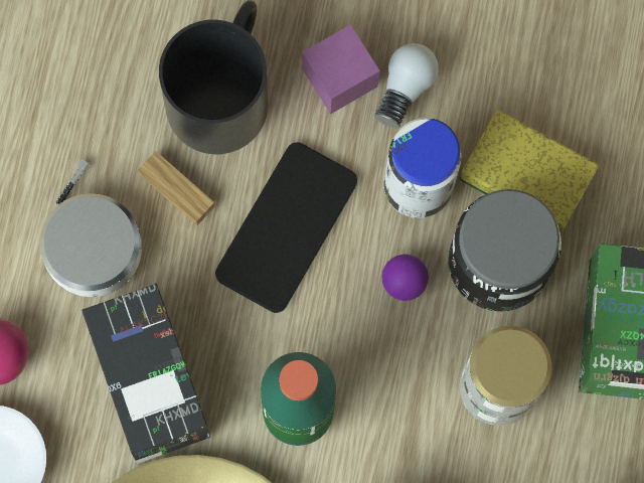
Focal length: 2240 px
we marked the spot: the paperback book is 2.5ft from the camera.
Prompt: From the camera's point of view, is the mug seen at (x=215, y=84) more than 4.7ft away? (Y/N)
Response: Y.

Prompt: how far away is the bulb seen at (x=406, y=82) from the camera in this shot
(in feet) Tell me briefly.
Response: Looks like 6.3ft.

